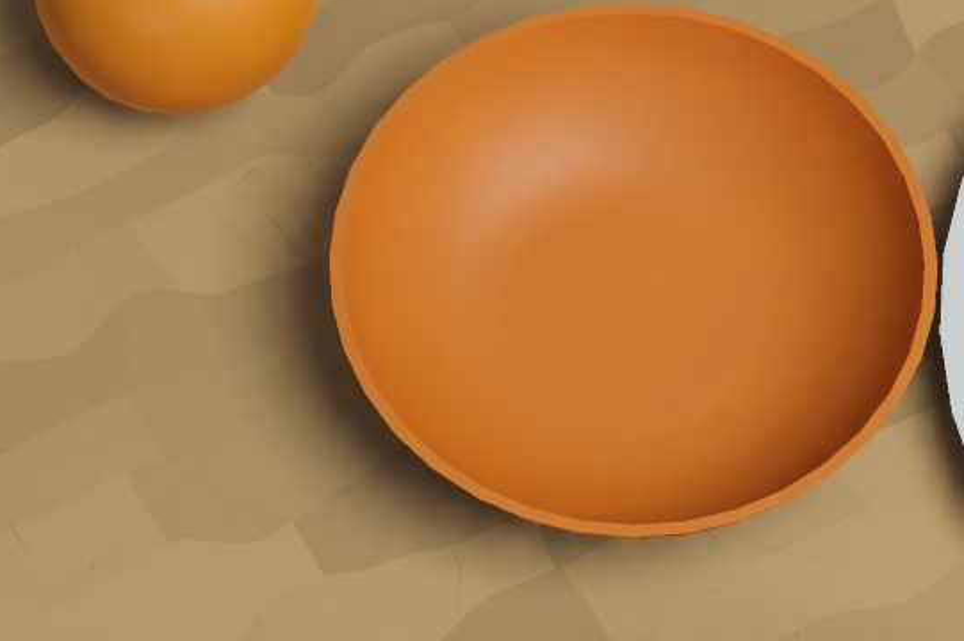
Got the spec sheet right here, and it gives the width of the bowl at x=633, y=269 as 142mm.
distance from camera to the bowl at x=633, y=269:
1148mm
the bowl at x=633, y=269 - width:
142mm
